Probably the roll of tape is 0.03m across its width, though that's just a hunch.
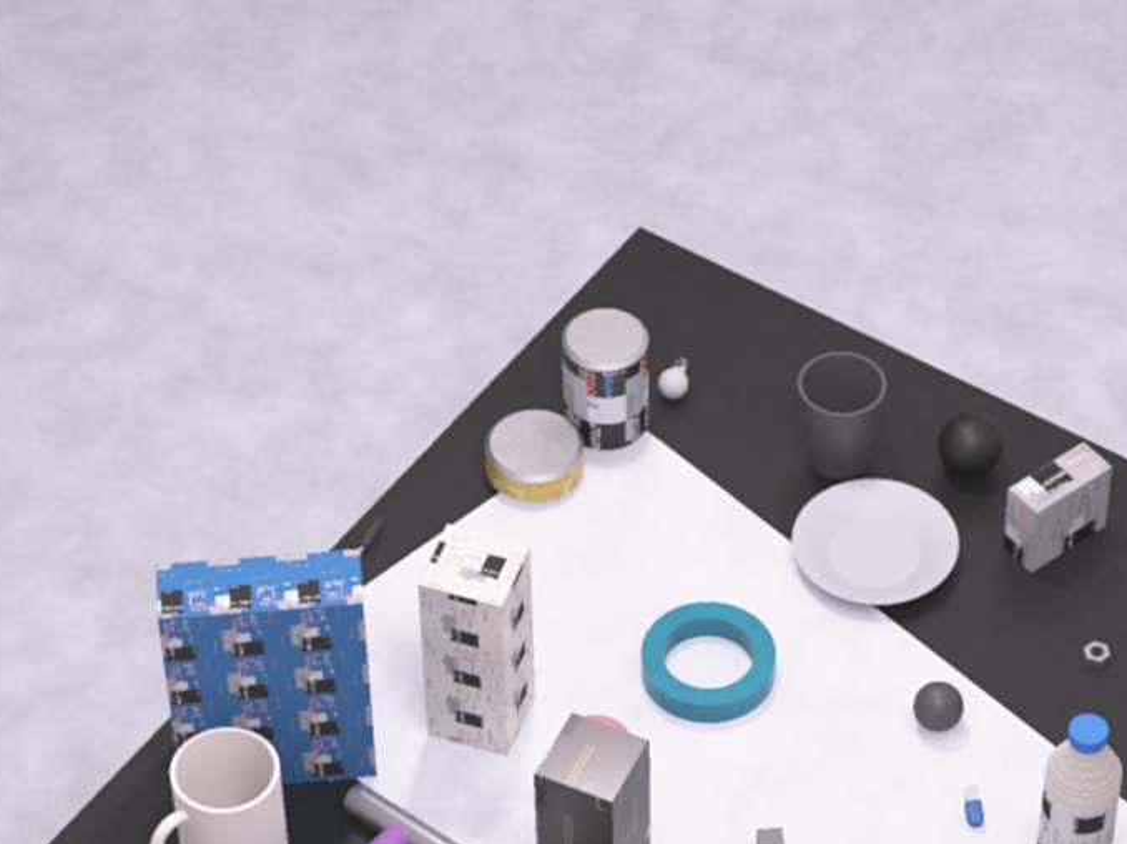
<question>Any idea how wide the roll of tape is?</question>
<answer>0.11m.</answer>
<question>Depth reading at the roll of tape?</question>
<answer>3.55m.</answer>
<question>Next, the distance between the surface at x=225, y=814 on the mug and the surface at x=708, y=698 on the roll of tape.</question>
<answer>0.43m.</answer>
